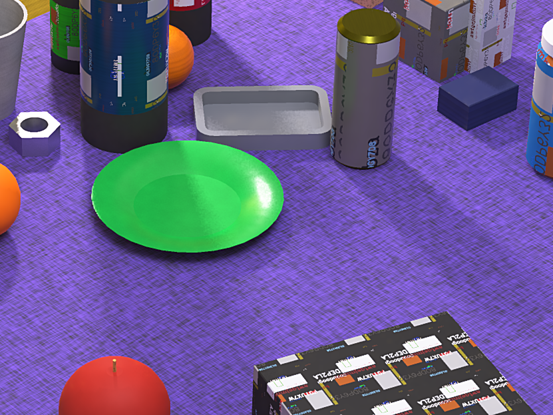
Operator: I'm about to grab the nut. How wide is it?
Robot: 0.04 meters
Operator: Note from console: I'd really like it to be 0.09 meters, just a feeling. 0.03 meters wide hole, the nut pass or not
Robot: no
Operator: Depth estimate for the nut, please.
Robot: 2.19 meters
